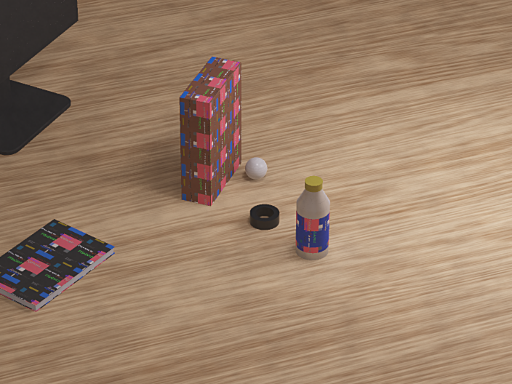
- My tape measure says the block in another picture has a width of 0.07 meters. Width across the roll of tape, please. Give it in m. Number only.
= 0.05
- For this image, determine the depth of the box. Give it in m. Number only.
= 3.16
